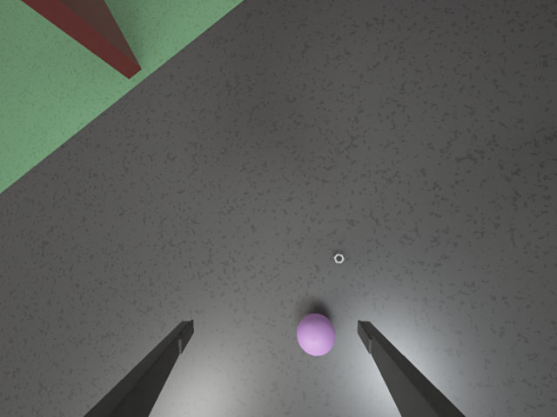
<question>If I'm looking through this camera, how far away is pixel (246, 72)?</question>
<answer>34.9 cm</answer>
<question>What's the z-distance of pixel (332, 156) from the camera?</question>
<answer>31.3 cm</answer>
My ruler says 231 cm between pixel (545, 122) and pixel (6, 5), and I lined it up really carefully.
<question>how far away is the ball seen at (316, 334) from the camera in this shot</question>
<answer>26 cm</answer>
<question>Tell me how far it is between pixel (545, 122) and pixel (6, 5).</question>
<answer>231 cm</answer>
